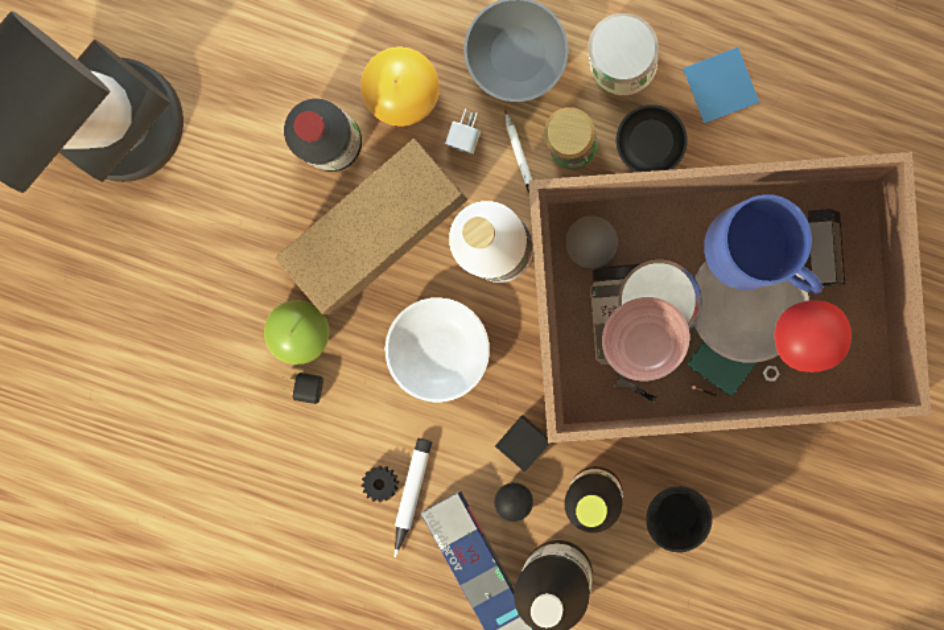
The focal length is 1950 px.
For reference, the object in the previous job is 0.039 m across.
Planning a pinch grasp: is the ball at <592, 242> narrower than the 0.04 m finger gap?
no
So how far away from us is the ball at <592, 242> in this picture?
Somewhere near 2.09 m.
